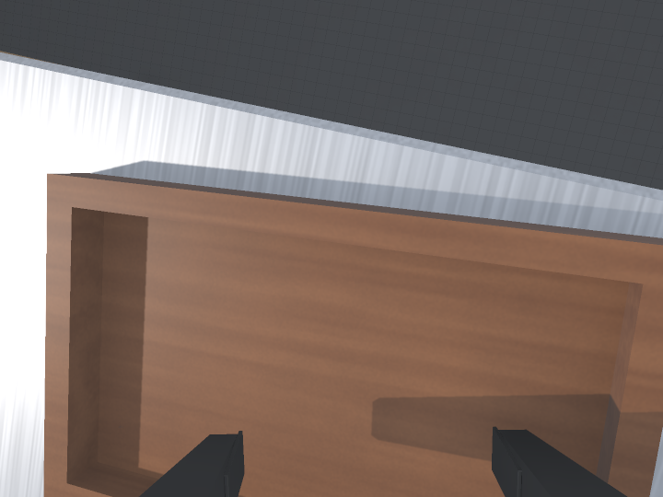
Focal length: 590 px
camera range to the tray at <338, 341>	133 millimeters
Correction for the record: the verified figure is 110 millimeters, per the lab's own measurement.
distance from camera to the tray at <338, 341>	110 millimeters
